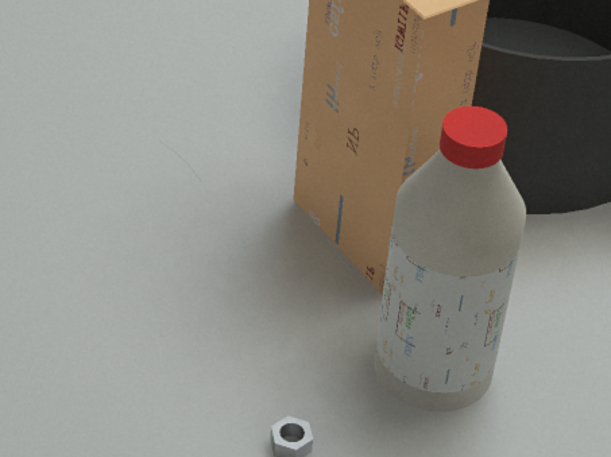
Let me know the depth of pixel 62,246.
36.2 inches
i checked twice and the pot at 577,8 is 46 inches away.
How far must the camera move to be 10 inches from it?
36 inches
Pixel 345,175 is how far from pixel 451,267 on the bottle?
5.8 inches
